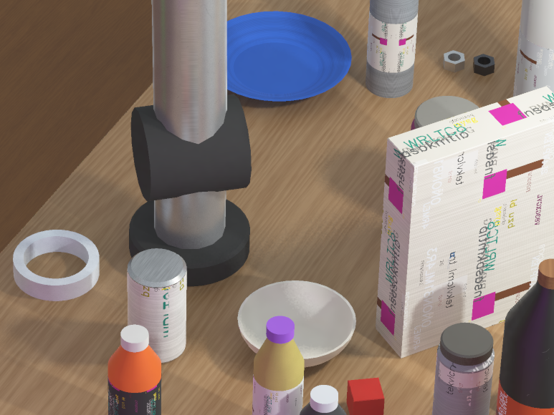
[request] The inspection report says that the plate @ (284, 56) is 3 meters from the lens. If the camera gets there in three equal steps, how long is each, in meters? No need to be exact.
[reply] 1 meter.
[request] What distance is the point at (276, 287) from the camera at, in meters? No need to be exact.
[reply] About 2.7 meters.
